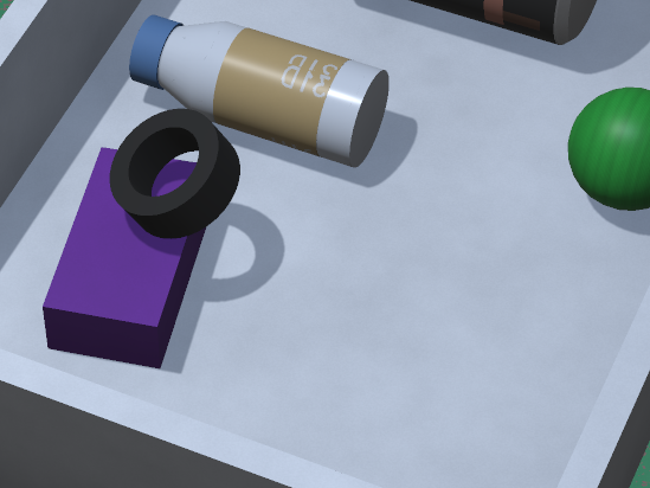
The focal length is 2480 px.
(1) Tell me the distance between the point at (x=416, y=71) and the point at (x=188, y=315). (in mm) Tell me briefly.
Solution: Somewhere around 167mm.
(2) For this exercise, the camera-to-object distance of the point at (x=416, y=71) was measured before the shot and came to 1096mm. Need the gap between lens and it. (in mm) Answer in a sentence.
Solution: I'll go with the given 1096mm.
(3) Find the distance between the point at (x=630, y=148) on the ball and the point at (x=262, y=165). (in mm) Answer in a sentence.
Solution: I get 158mm.
